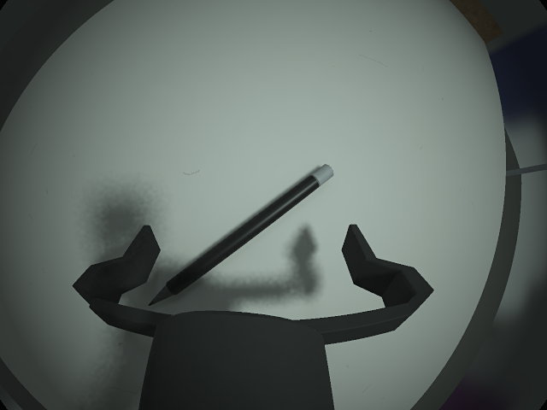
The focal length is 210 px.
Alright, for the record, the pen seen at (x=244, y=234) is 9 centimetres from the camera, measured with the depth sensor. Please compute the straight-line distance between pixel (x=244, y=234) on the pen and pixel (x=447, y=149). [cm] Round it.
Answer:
19 centimetres.
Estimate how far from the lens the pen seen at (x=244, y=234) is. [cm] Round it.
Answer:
9 centimetres.
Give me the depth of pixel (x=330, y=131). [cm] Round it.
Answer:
11 centimetres.
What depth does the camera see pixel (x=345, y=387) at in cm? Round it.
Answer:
10 centimetres.
